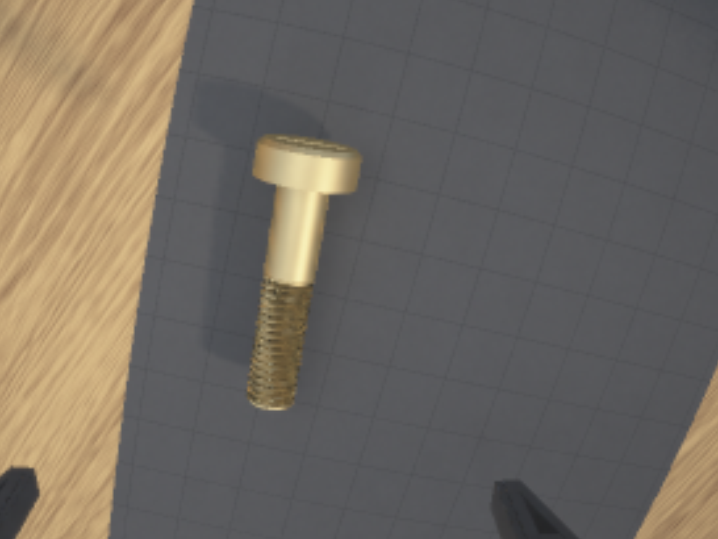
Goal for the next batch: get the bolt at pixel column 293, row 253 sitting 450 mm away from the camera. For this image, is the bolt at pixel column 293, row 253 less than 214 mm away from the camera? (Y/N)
N

